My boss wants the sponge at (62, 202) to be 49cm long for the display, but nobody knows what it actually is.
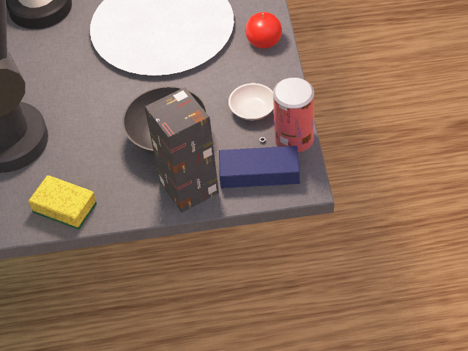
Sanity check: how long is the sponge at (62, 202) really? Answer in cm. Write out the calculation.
Depth ≈ 150.2 cm
Edge pixels: (35, 191), (90, 212)
Span in pixels = sqrt((90 - 35)^2 + (212 - 191)^2) = 59 px
Focal length ≈ 950 px
Actual span = depth * span in pixels / focal length = 150.2 * 59 / 950 = 9.3 cm
